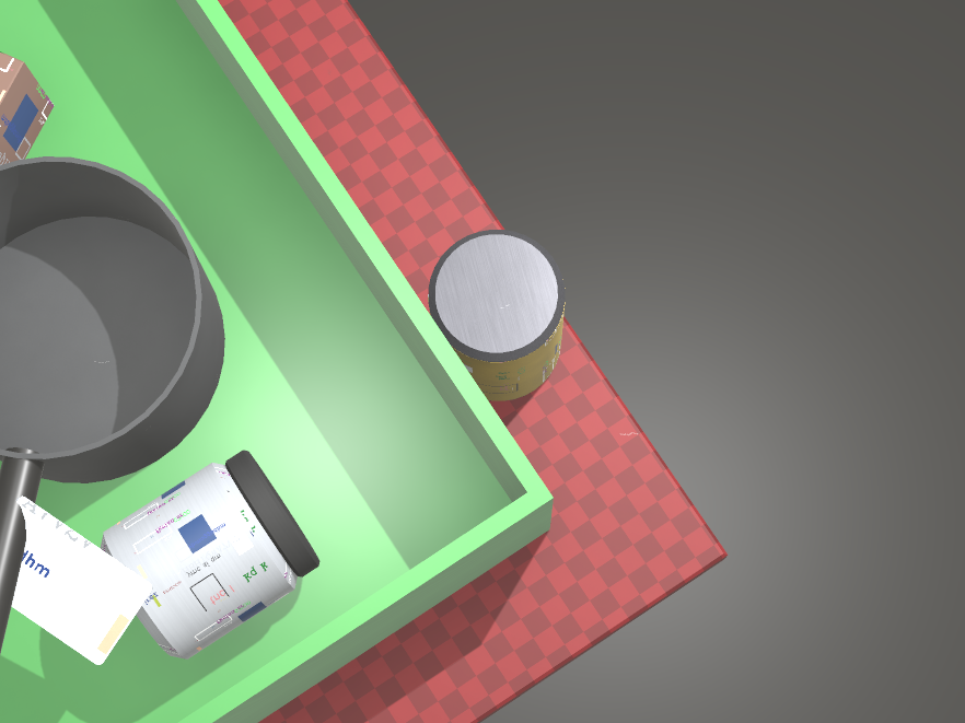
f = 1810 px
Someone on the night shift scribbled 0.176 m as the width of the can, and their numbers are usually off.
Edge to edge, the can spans 0.071 m.
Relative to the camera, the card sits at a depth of 0.958 m.
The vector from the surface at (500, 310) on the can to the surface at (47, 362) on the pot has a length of 0.288 m.
